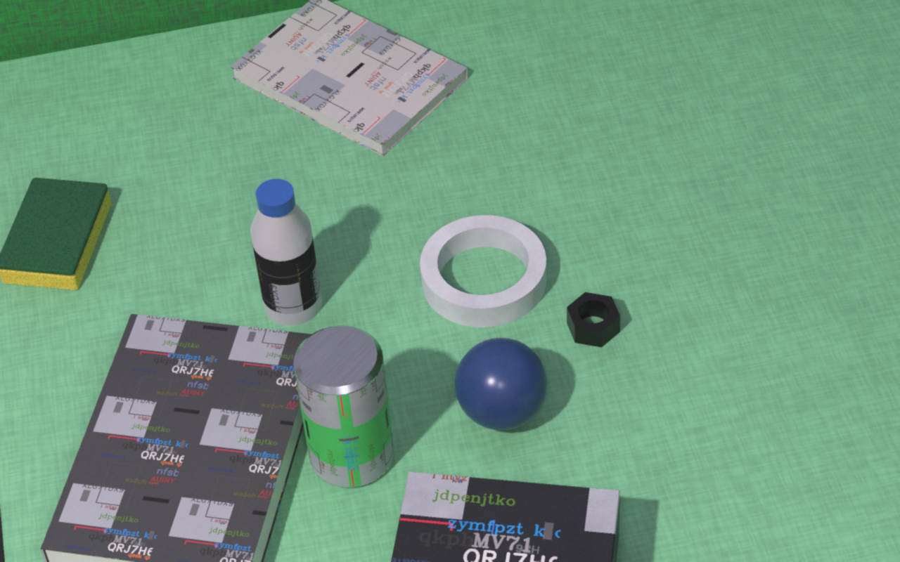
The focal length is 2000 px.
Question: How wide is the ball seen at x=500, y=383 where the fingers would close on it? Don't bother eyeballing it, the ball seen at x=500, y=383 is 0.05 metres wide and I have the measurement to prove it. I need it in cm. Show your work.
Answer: True span = 5.0 cm (your figure)
Answer: 5.0 cm
